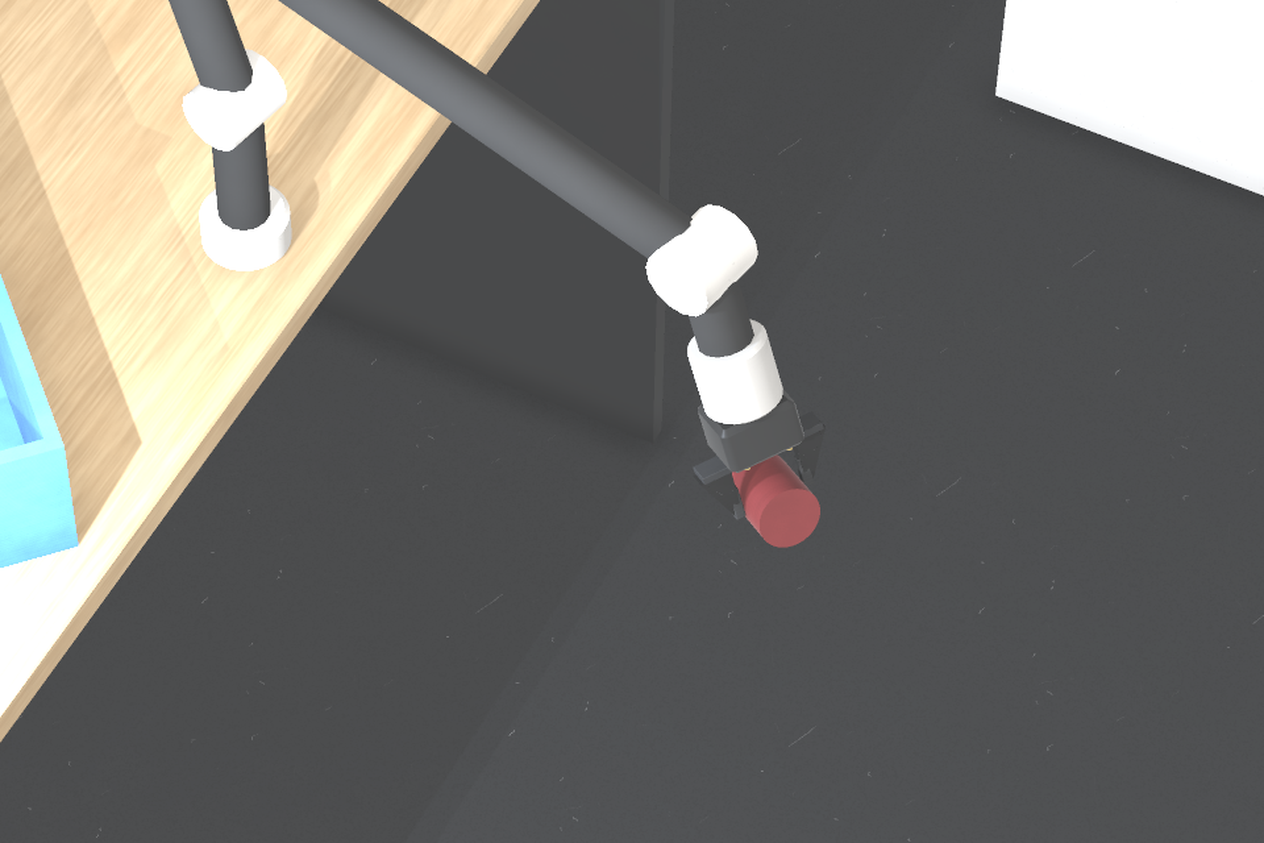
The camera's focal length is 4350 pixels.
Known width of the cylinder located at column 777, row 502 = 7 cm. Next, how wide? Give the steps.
True span = 7.0 cm, as given
Answer: 7.0 cm
